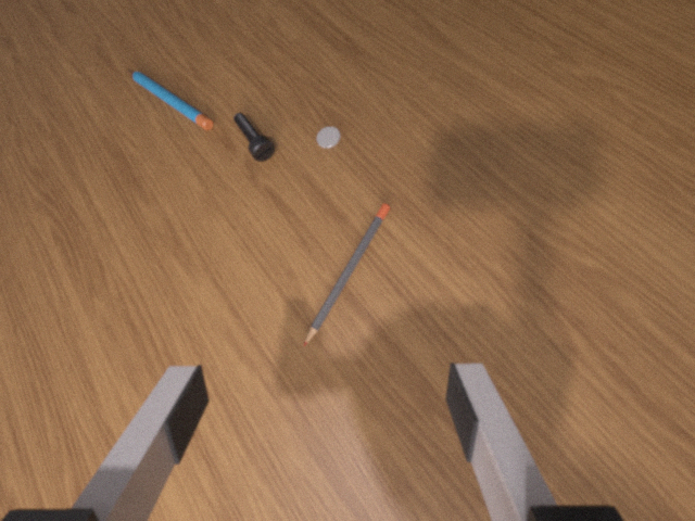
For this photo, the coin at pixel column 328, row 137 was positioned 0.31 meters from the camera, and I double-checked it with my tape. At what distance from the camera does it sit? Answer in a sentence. The camera sees the coin at pixel column 328, row 137 at a depth of 0.31 meters.
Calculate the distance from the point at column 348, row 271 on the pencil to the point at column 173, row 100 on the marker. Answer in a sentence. The 3D distance between the point at column 348, row 271 on the pencil and the point at column 173, row 100 on the marker comes to 0.258 meters.
